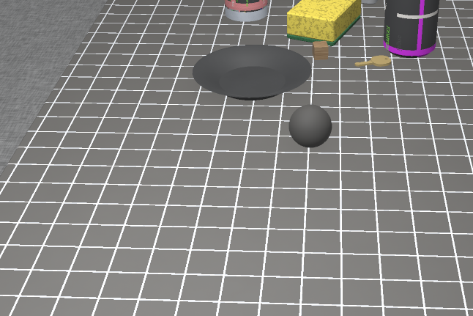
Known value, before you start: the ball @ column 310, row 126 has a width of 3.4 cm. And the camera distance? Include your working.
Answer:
True size = 3.4 cm (given)
Endpoints: (295, 111), (325, 141)
Size in the image = √((325 − 295)² + (141 − 111)²) = 42 px
Focal length ≈ 860 px
Depth = focal length × true size ÷ size in the image = 860 × 3.4 ÷ 42 = 69.6 cm
